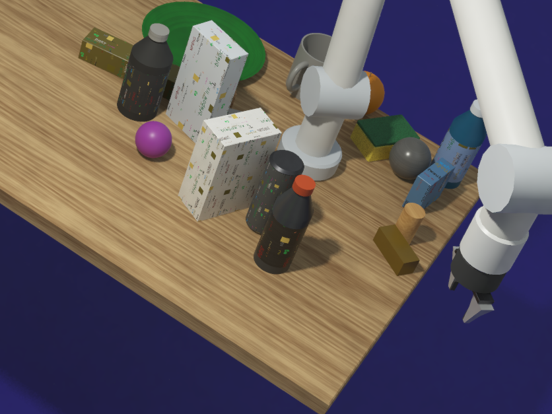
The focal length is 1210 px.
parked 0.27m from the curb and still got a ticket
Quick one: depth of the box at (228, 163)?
The depth is 1.73m.

